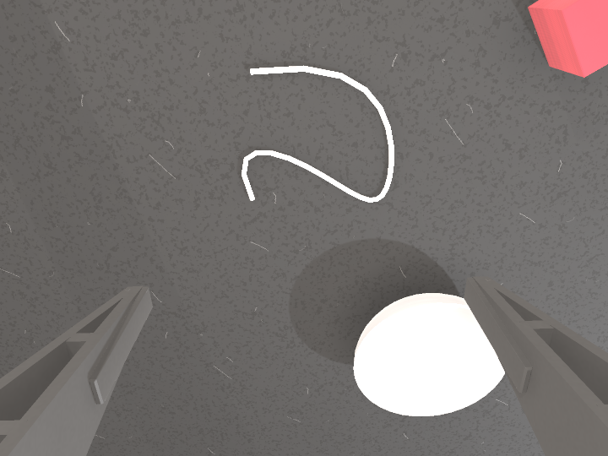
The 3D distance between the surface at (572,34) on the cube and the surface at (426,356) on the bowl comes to 30 centimetres.
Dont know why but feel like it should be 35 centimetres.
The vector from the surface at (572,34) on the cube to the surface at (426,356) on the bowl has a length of 30 centimetres.
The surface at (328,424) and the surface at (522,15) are 43 centimetres apart.
